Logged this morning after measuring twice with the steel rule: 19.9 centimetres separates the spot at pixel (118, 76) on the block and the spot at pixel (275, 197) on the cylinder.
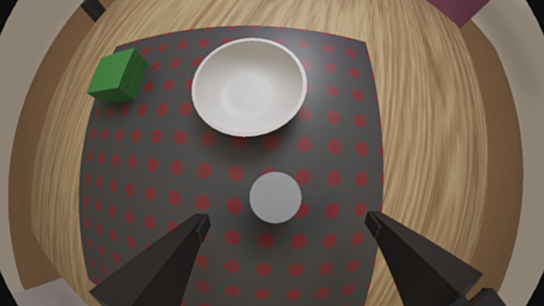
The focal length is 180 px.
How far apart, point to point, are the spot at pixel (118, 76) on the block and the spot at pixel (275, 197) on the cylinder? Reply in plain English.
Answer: According to the information above, 19.9 centimetres.
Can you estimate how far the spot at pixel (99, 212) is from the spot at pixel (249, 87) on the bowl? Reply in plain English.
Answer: Straight line: 23.1 centimetres.
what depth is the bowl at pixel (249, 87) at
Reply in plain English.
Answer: It's 16.8 centimetres away.
